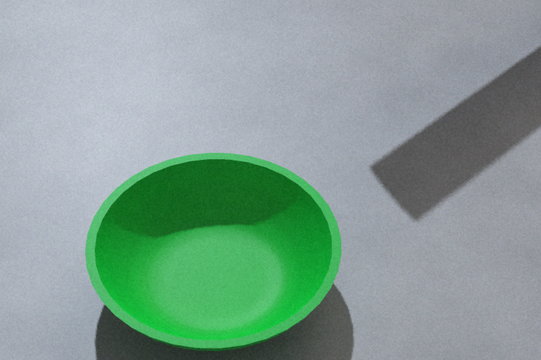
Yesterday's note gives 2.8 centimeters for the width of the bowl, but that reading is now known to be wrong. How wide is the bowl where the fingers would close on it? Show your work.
Depth ≈ 41.8 cm
Edges: (85, 251), (340, 251)
Span in pixels = 340 - 85 = 255 px
Focal length ≈ 1320 px
Actual span = depth * span in pixels / focal length = 41.8 * 255 / 1320 = 8.1 cm
